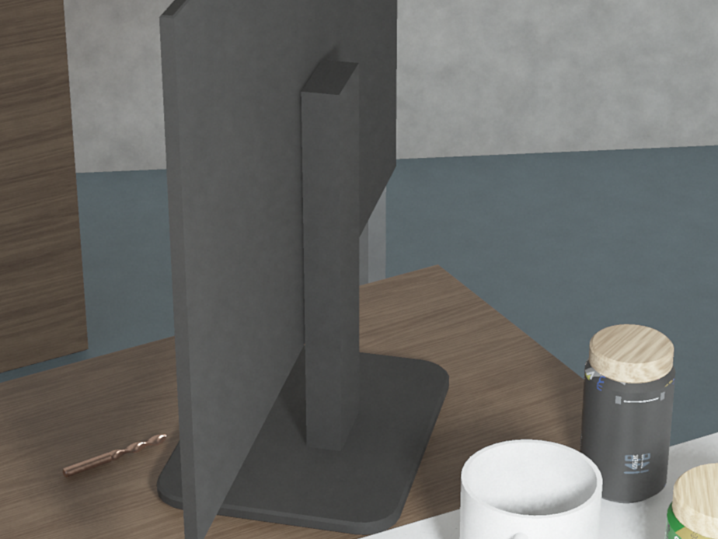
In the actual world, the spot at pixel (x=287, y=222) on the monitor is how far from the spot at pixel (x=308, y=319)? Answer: 96 millimeters
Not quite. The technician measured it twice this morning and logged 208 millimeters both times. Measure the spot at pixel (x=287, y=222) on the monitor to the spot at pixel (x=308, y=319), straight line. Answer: 208 millimeters
